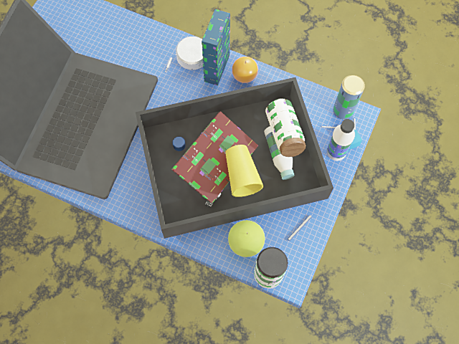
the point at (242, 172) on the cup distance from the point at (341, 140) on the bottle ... 0.24 m
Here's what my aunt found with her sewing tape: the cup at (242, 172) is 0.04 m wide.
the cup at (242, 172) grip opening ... 0.04 m
